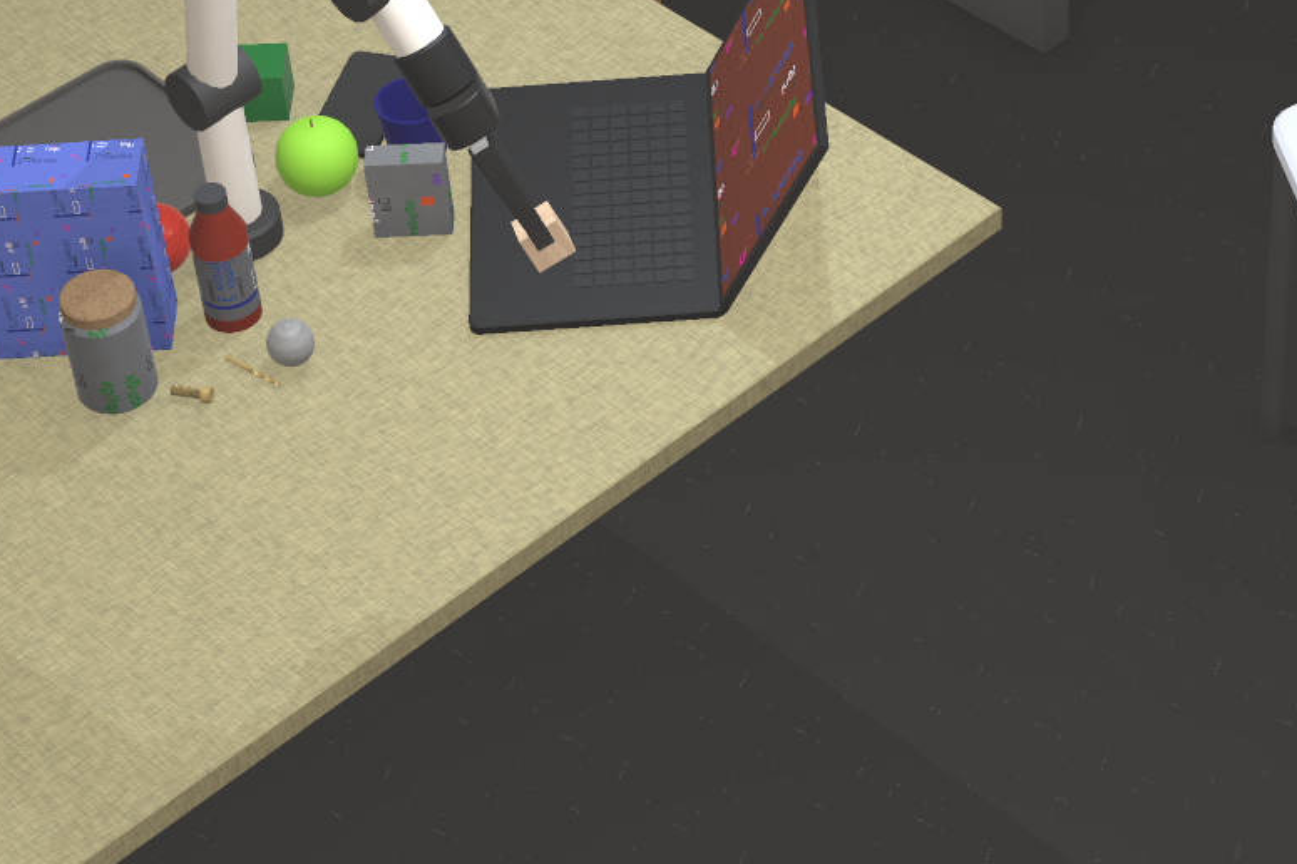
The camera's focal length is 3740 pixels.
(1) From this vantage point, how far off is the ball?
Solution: 3.42 m
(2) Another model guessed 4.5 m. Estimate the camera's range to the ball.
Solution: 3.42 m
